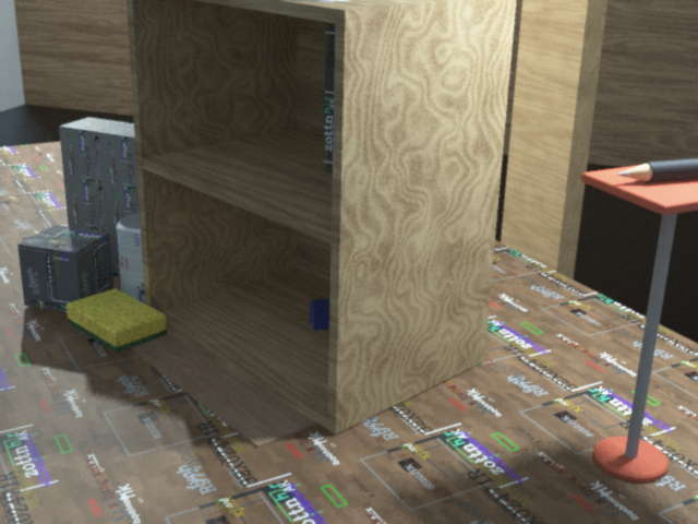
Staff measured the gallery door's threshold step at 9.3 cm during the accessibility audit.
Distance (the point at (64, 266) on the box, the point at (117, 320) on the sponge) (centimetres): 11.4
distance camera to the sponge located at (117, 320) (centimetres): 109.5
